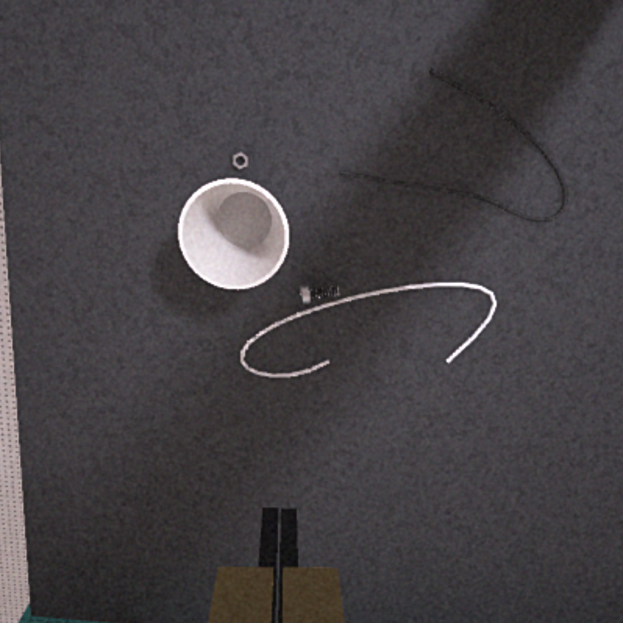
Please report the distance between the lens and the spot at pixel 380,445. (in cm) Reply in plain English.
Looks like 50.4cm.
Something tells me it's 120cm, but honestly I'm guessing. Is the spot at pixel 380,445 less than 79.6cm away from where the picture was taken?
yes
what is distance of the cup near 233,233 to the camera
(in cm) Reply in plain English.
That's 40.7cm.
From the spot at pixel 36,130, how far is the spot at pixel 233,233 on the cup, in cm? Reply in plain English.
Roughly 19.3cm in a straight line.
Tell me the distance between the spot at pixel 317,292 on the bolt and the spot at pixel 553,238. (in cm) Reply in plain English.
About 24cm, straight-line.
